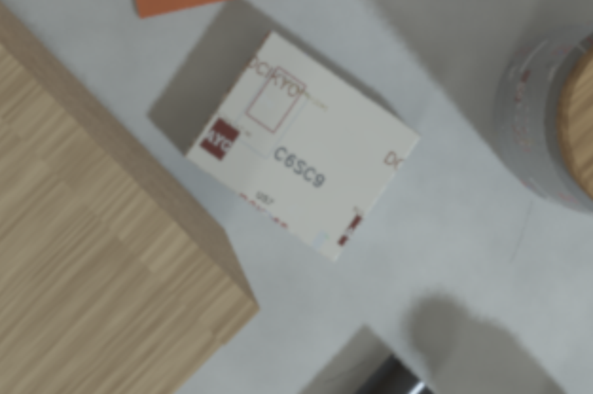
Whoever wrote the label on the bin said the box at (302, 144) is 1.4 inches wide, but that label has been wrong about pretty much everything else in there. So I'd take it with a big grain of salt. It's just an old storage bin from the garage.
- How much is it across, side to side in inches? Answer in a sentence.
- Width-wise, the box at (302, 144) comes in at 3.2 inches.
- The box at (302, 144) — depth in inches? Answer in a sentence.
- Measured from the camera, the box at (302, 144) is 35.3 inches away.
